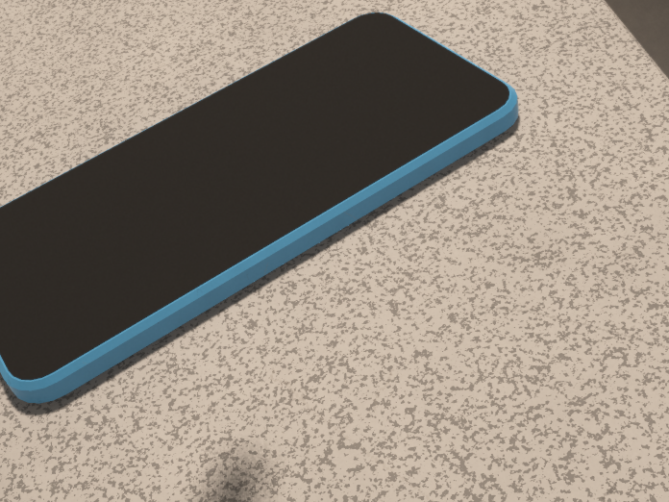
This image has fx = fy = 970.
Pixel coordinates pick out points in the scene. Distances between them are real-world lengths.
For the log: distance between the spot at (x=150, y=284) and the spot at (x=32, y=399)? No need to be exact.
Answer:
4 cm
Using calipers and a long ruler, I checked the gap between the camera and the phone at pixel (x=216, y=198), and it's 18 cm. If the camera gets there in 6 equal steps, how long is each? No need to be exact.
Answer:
3 cm
